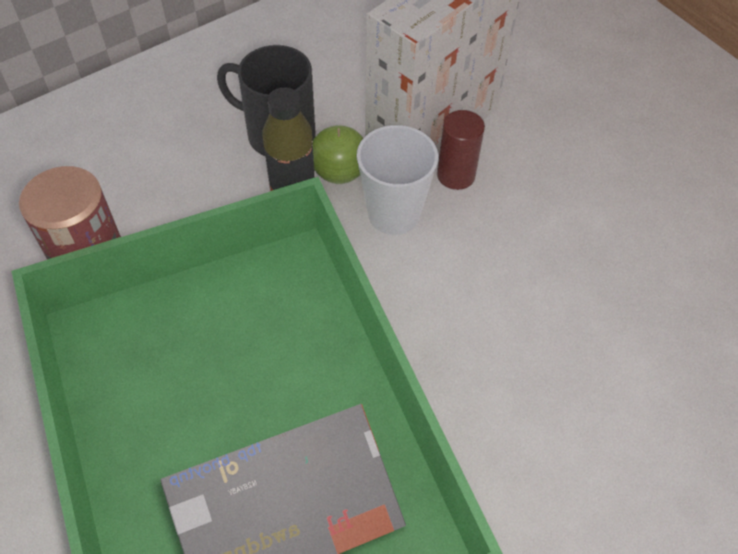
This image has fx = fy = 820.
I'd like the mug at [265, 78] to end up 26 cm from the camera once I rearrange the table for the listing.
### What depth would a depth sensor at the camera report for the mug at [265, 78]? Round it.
approx. 92 cm

